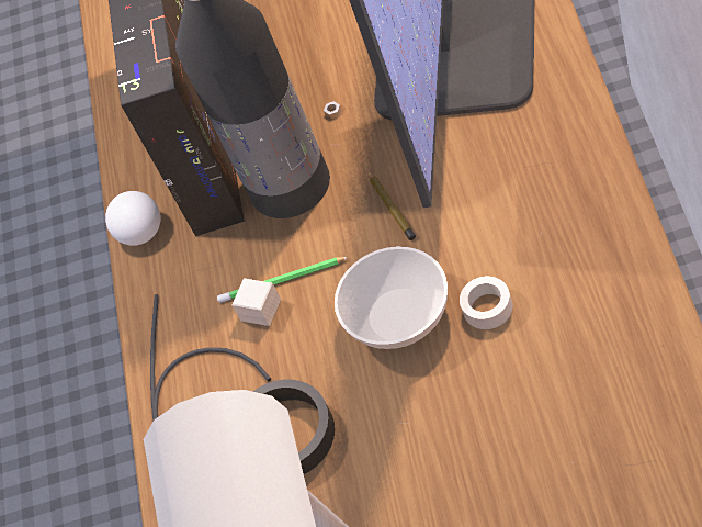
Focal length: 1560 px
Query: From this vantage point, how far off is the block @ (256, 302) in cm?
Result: about 152.1cm
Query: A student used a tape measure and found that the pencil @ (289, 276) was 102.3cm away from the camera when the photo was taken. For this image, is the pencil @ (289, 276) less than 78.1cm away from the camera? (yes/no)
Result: no
